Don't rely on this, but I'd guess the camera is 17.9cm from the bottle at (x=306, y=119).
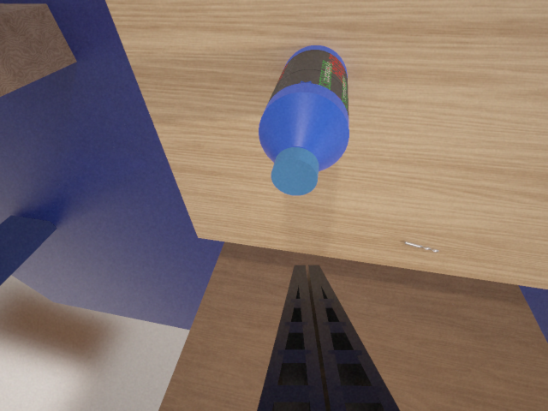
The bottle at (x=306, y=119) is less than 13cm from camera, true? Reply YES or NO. NO
